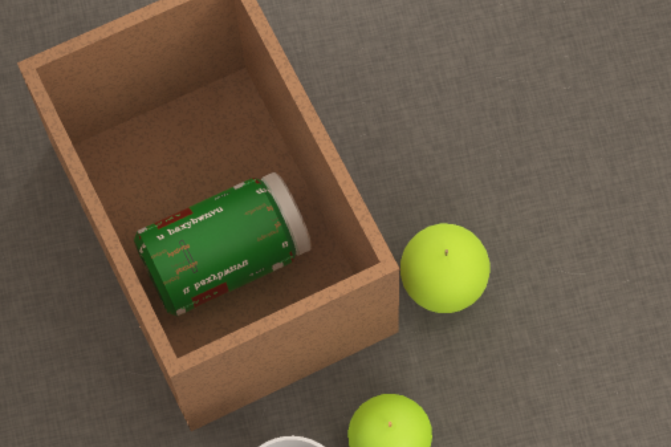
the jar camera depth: 1.63 m.
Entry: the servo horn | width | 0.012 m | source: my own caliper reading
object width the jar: 0.08 m.
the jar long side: 0.14 m.
